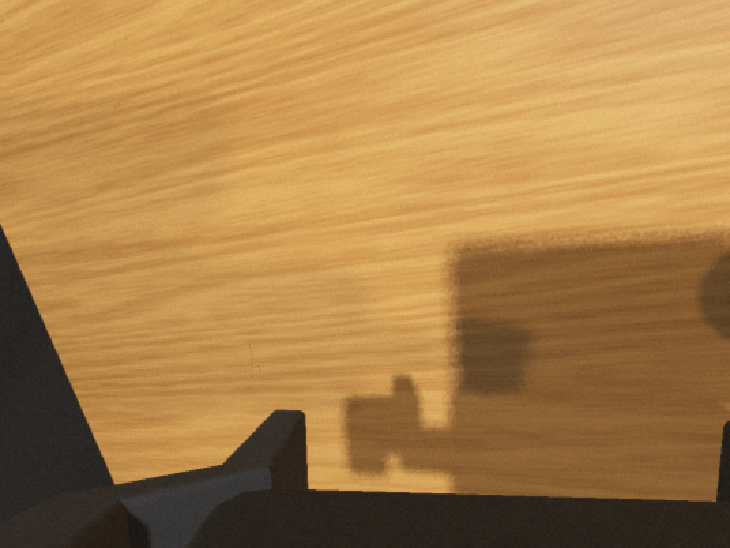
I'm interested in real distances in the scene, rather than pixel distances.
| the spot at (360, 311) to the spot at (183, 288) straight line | 3 inches. |
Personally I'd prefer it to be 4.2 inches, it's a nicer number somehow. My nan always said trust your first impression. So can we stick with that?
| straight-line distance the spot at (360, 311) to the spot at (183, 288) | 3 inches. |
